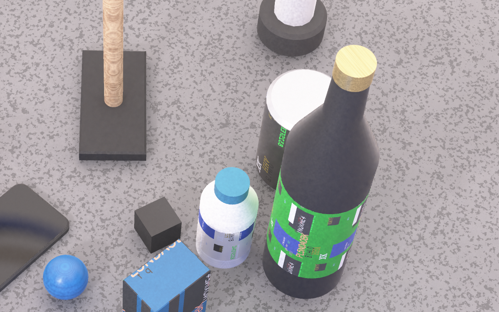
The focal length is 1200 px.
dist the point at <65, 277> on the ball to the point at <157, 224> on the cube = 9.8 cm
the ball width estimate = 3.9 cm
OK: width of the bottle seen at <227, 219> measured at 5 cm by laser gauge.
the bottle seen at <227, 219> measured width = 5 cm
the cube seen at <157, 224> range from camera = 107.9 cm
